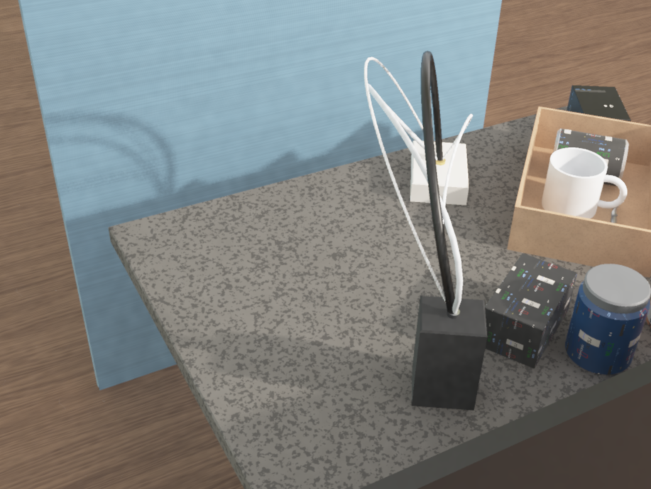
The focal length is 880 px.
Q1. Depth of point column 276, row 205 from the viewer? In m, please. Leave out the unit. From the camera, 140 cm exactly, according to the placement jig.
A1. 1.4

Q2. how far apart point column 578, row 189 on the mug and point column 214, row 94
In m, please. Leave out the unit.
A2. 0.737

